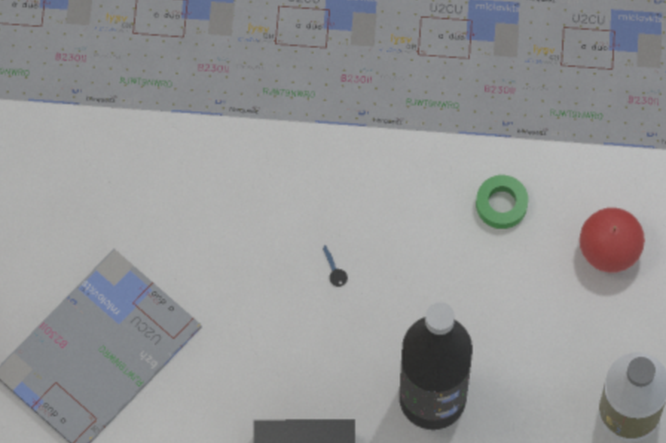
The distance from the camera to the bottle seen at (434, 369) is 3.61 m.
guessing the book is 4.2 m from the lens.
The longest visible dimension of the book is 0.2 m.
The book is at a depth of 3.83 m.
